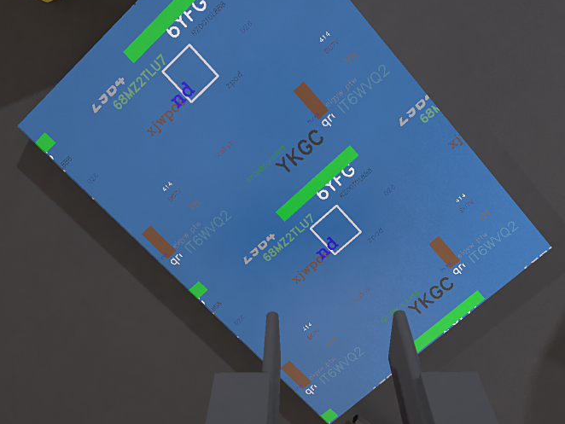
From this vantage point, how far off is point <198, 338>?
22.7 centimeters

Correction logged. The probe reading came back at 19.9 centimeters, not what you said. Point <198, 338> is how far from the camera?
19.9 centimeters

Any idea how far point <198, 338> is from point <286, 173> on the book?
8.6 centimeters

